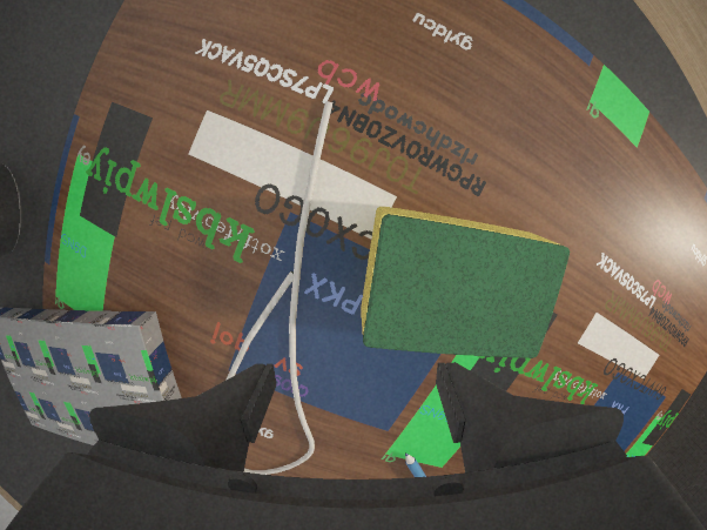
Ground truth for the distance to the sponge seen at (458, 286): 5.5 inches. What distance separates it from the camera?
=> 5.5 inches.
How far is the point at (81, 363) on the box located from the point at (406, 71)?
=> About 10.6 inches.
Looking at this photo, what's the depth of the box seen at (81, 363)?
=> About 6.8 inches.
